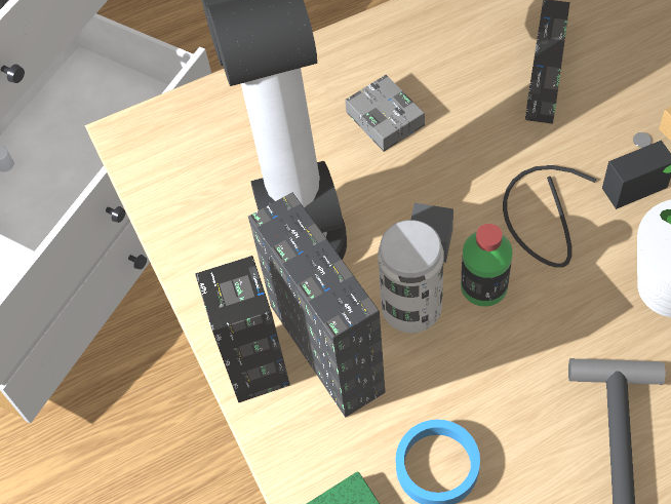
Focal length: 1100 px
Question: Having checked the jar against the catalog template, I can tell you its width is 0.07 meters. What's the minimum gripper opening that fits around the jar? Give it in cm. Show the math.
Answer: Actual size = 7.0 cm (your figure)
No estimate is needed, so the answer is 7.0 cm.
